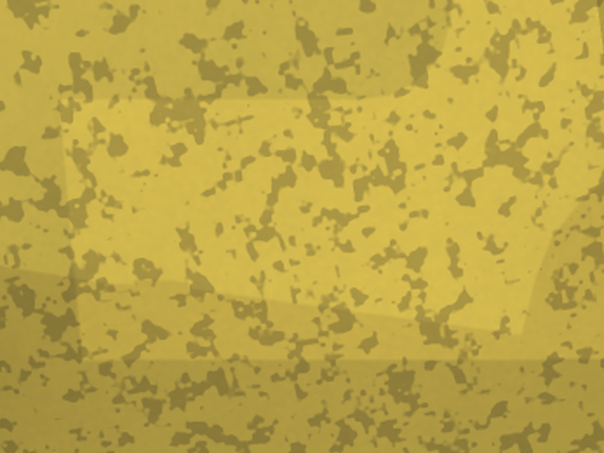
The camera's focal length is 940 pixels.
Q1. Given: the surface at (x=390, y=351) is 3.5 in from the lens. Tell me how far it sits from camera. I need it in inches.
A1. 3.5 in

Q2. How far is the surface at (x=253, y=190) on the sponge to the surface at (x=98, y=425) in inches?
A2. 1.1 in

